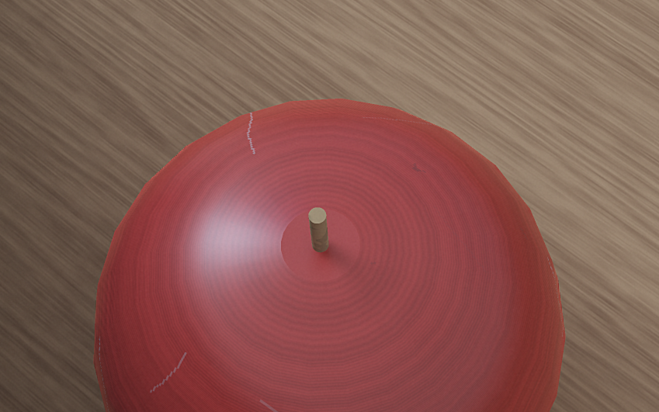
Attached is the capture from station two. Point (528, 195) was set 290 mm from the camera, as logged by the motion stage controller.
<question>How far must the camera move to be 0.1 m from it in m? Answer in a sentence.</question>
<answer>That would be 0.19 m.</answer>
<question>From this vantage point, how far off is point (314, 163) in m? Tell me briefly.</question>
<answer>Depth: 0.204 m.</answer>
